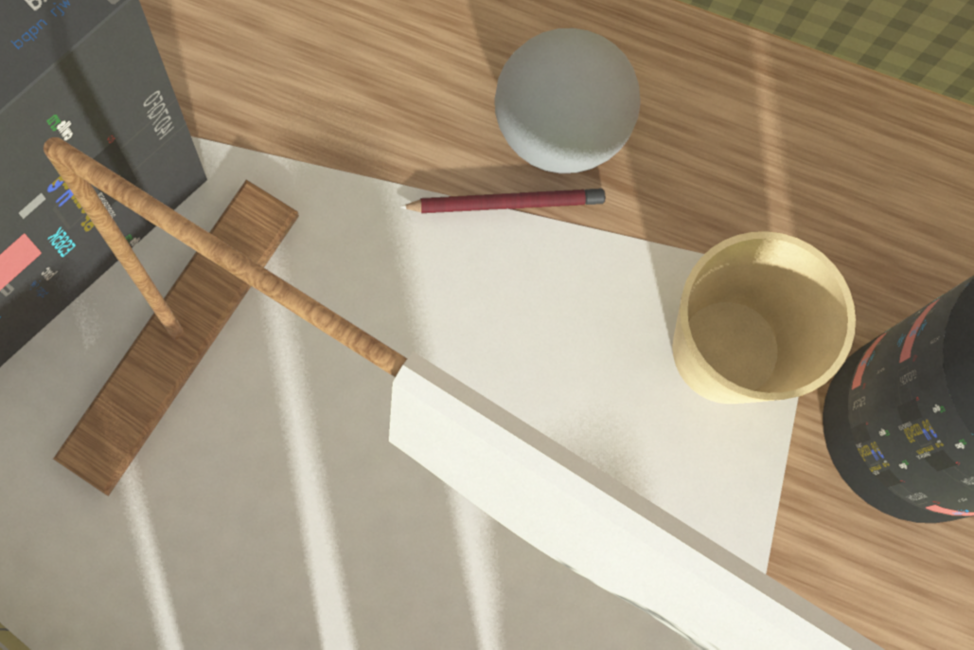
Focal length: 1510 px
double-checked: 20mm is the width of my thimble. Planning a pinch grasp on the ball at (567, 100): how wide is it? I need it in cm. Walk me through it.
Depth ≈ 68.5 cm
Endpoints: (502, 132), (632, 67)
Apparent size = sqrt((632 - 502)^2 + (132 - 67)^2) = 145 px
Physical size = depth * apparent size / focal length = 68.5 * 145 / 1510 = 6.6 cm
